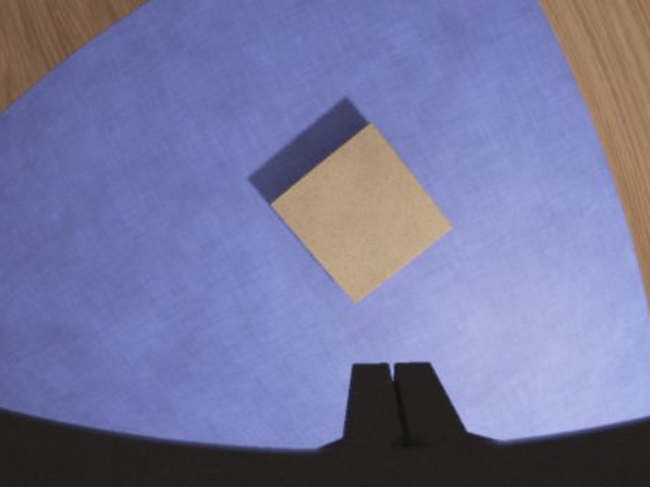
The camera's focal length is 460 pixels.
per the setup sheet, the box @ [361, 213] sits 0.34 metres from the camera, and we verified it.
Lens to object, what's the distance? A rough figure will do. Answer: 0.34 metres
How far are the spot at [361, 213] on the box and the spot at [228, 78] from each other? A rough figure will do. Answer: 0.15 metres
